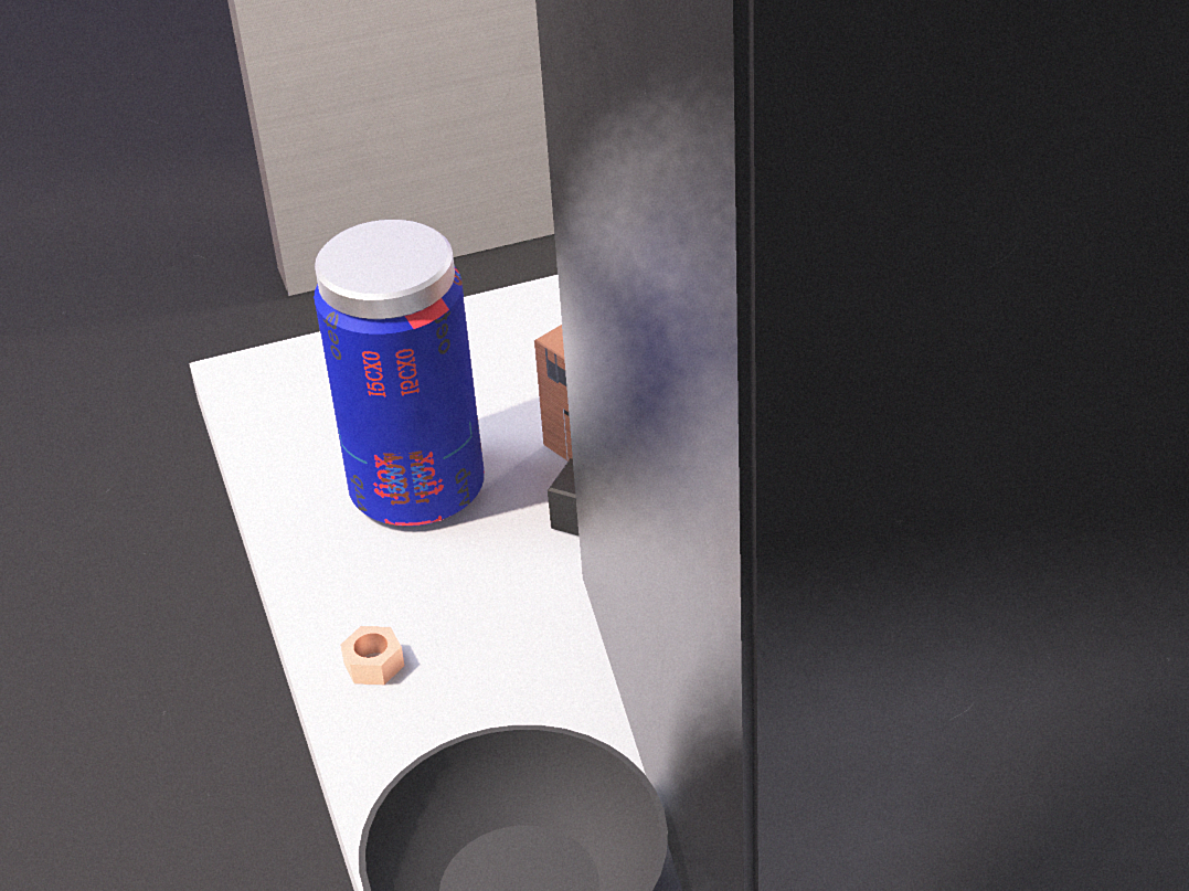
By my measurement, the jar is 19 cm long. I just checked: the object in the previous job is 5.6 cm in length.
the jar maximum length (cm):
19
